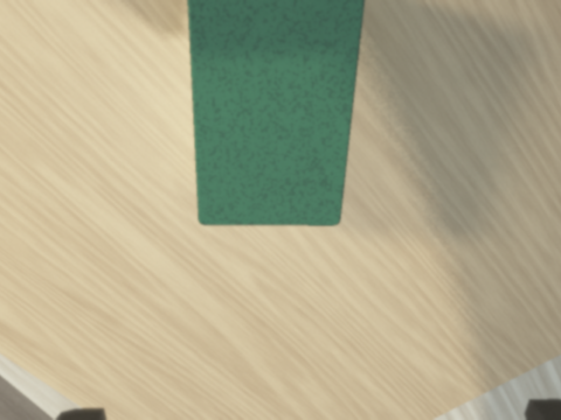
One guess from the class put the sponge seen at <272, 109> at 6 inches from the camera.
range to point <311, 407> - 12 inches
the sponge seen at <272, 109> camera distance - 7 inches
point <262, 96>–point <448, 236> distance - 5 inches
